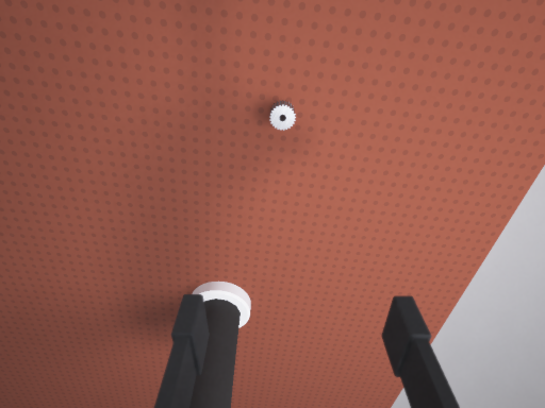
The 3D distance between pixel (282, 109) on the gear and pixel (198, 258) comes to 23.4 centimeters.
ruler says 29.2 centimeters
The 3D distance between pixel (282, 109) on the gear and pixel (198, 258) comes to 29.2 centimeters.
